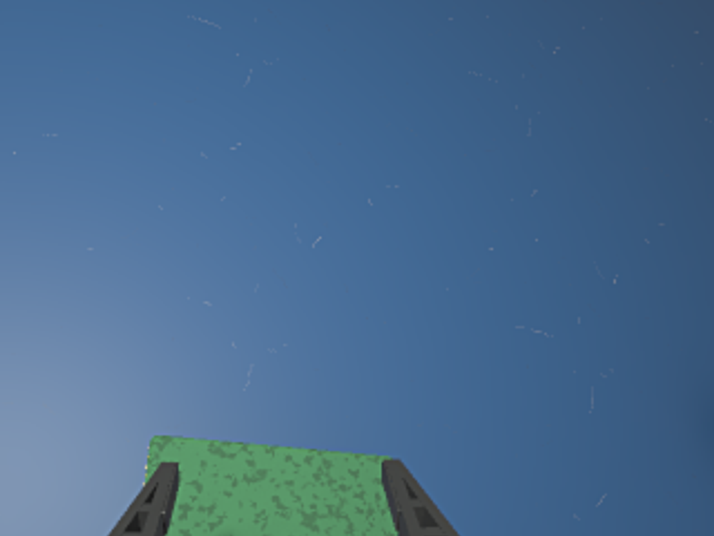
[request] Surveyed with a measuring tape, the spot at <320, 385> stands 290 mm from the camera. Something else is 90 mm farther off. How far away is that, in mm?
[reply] 380 mm.
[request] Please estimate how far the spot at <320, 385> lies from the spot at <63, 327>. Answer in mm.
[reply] 125 mm.
